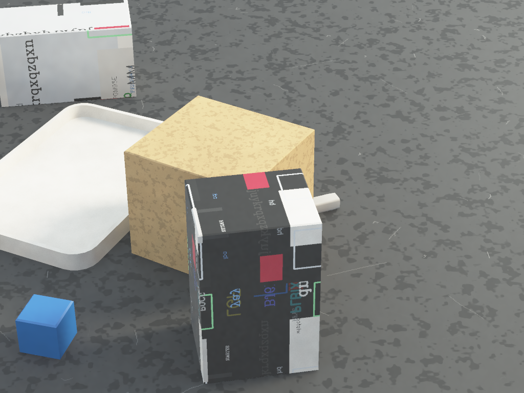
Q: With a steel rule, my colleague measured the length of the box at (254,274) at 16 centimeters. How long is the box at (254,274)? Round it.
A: That's given as 16 centimeters.
